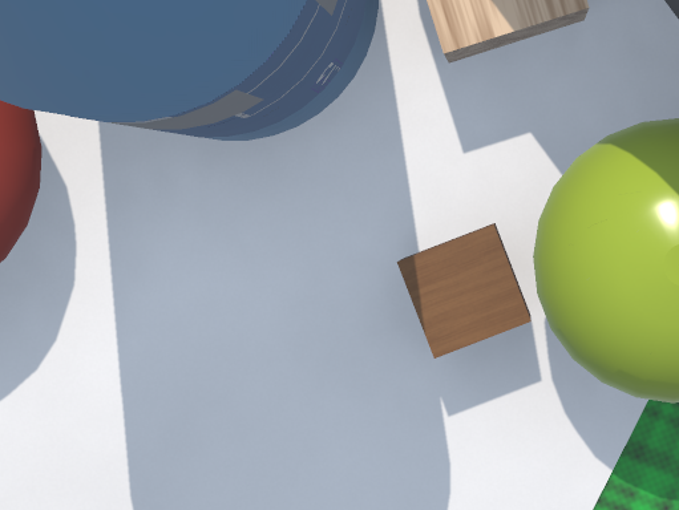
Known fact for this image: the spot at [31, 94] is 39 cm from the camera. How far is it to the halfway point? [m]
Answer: 0.195
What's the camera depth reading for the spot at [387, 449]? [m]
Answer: 0.607
